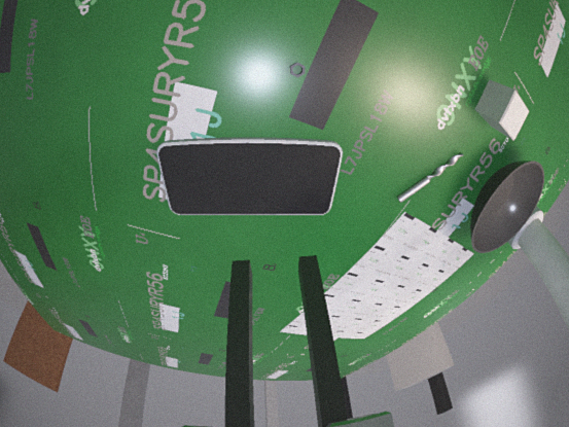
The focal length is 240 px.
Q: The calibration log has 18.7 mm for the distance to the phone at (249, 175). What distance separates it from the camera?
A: 18.7 mm can't be right. It looks like about 18.7cm.
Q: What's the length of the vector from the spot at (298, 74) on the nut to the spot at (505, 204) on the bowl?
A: 32.6cm
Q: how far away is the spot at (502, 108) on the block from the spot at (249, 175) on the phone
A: 23.1cm
